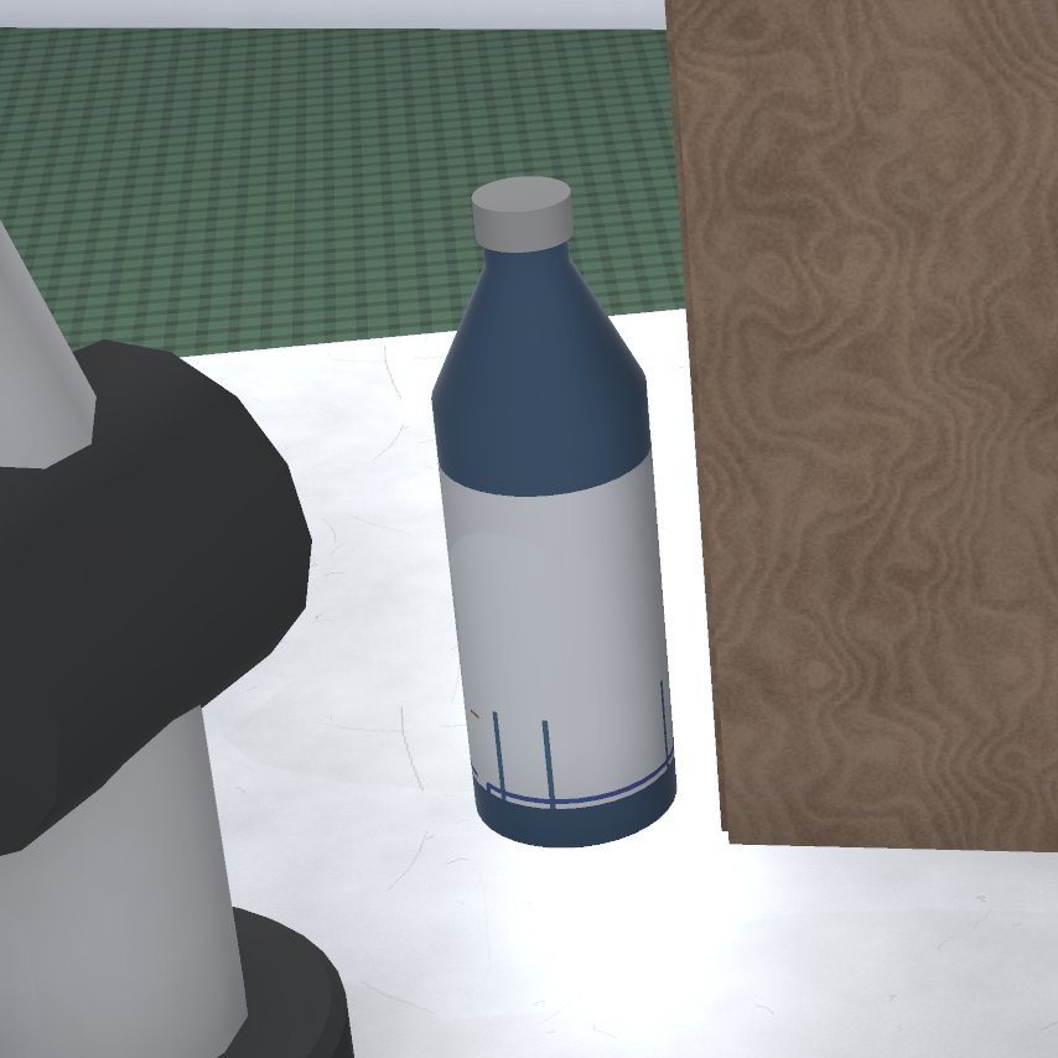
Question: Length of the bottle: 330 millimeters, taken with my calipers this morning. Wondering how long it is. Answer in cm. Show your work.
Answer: Physical size = 33.0 cm (your figure)
Answer: 33.0 cm
